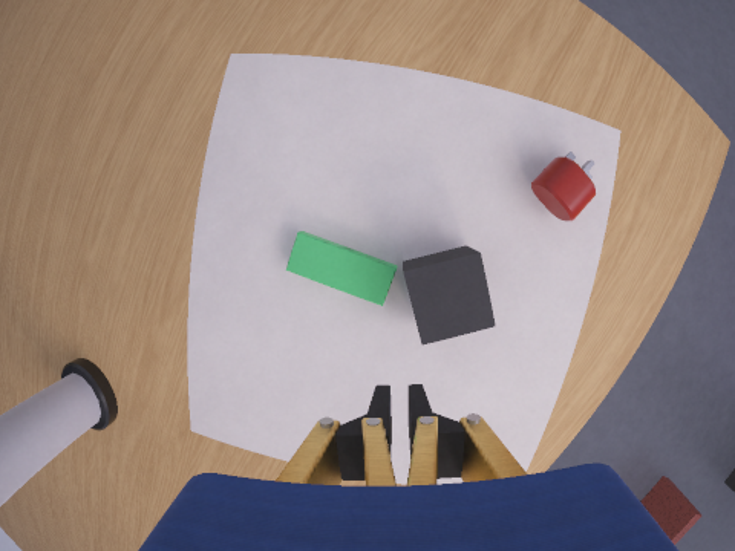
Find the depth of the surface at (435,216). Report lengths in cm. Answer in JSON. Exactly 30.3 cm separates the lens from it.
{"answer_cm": 30.3}
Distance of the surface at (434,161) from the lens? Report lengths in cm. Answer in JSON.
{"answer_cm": 29.5}
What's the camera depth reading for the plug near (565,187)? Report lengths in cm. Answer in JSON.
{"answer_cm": 24.7}
